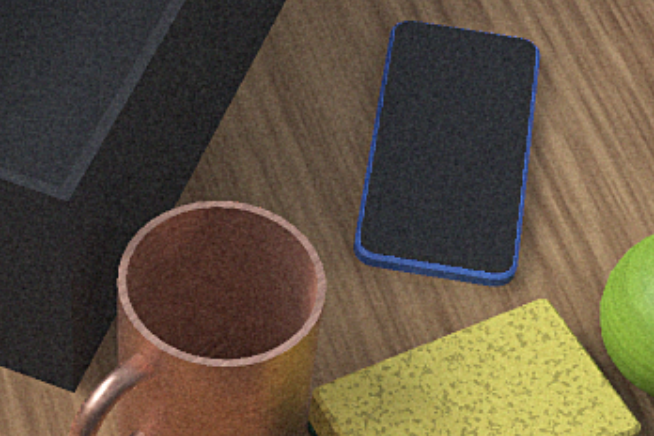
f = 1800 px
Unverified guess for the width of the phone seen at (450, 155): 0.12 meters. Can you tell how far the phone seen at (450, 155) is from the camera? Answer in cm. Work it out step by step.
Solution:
Actual size ≈ 6.9 cm
Opposite edges: (373, 140), (526, 165)
Apparent size = √((526 - 373)² + (165 - 140)²) = 155 px
Distance = focal length · actual size / apparent size = 1800 · 6.9 / 155 = 80.1 cm
